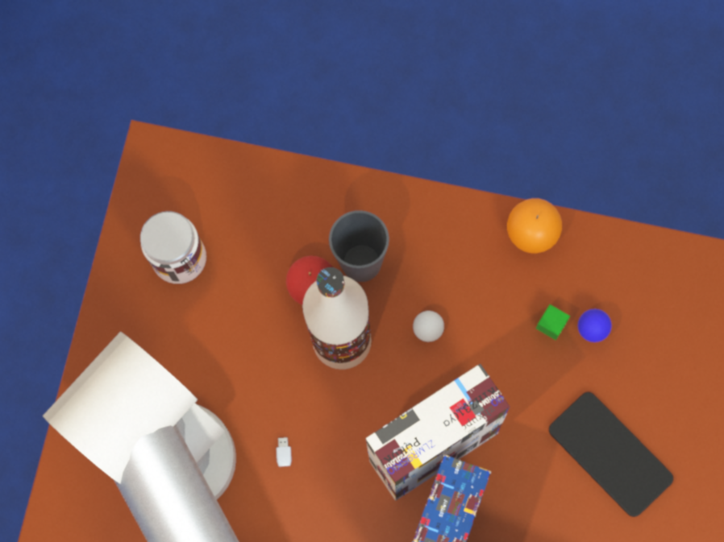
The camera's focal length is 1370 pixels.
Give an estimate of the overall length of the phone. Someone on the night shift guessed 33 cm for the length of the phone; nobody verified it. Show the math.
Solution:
Depth ≈ 173.8 cm
Edge pixels: (566, 408), (654, 499)
Size in the image = √((654 - 566)² + (499 - 408)²) = 127 px
Real size = depth · size in the image / focal length = 173.8 · 127 / 1370 = 16.1 cm
